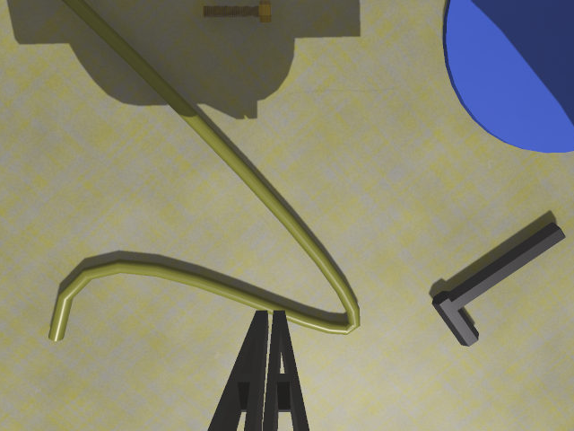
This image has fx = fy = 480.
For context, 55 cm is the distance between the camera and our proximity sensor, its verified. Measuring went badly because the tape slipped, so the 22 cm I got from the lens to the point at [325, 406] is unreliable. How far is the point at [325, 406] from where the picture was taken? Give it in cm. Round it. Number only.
21
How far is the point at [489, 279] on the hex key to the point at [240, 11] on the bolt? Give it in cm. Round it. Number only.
14
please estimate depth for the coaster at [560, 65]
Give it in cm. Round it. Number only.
17
